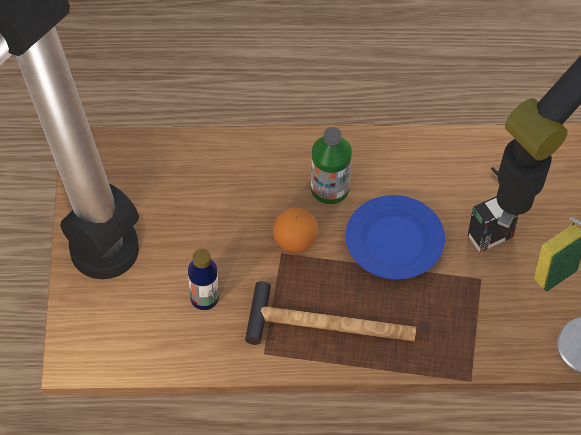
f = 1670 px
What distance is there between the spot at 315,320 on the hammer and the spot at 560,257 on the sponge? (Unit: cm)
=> 48 cm
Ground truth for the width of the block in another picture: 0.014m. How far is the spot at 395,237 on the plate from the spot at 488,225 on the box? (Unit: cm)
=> 17 cm
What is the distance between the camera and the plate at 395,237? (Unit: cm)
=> 294 cm
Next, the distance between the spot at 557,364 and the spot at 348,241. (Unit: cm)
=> 42 cm
